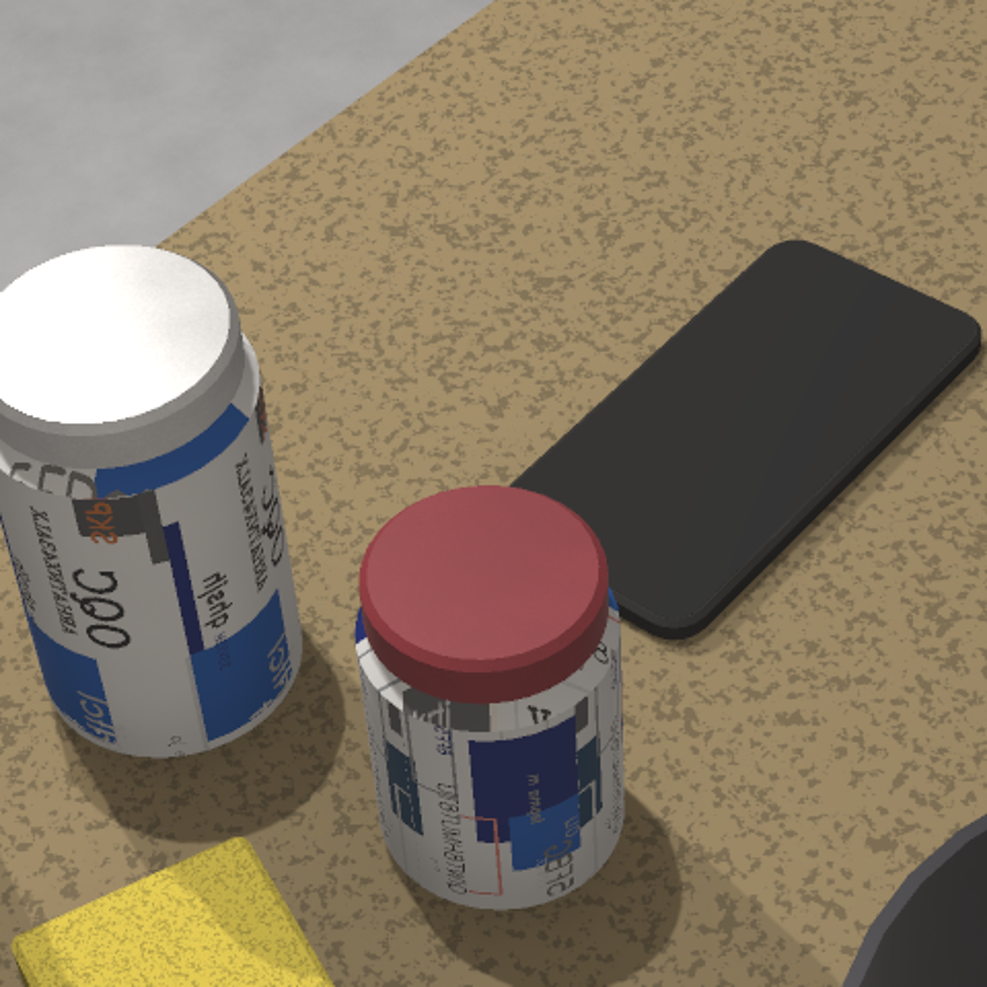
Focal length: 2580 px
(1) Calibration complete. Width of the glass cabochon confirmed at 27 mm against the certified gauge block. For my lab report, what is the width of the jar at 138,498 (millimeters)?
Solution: Roughly 67 mm.
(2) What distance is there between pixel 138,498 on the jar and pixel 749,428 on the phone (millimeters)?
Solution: The distance is about 206 mm.
